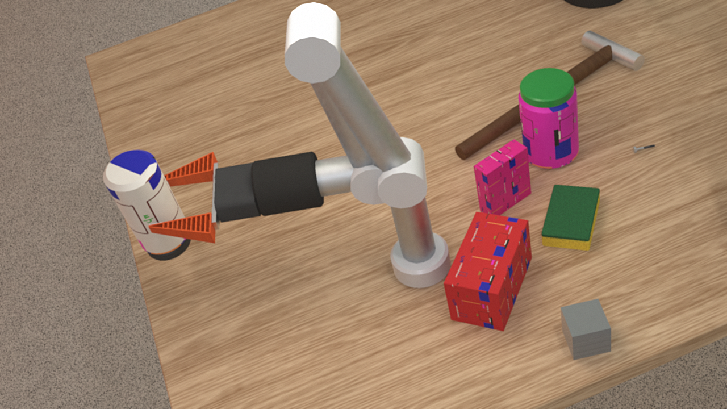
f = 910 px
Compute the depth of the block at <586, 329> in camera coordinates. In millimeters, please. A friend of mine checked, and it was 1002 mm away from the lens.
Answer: 1002
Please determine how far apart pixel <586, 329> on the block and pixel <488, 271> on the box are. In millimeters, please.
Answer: 128
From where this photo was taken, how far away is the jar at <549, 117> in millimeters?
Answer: 1182
